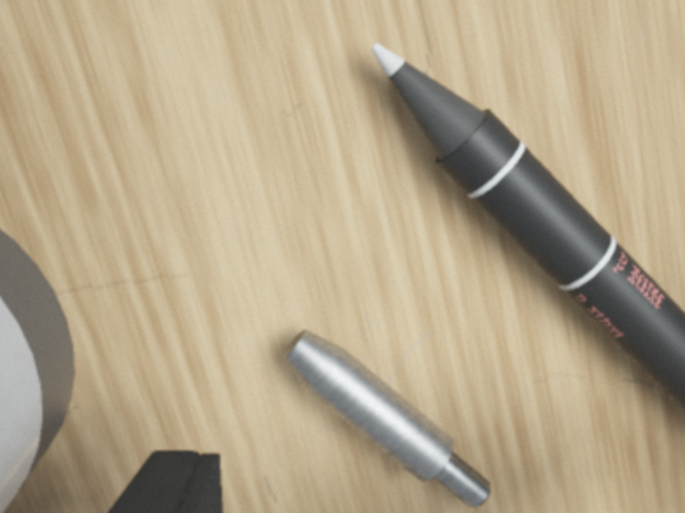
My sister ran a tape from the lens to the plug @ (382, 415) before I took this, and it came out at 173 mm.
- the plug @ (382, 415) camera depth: 173 mm
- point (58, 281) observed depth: 179 mm
